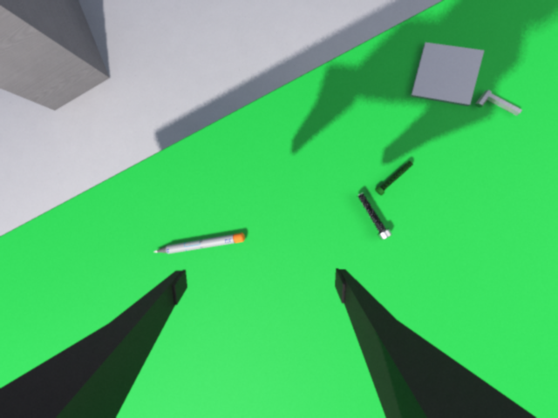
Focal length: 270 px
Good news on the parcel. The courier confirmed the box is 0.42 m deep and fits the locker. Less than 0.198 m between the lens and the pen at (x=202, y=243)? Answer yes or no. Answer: No
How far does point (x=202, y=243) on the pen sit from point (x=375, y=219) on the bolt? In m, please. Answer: 0.174 m
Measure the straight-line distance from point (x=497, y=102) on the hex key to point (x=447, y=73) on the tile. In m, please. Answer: 0.051 m
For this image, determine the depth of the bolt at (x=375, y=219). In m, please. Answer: 0.25 m
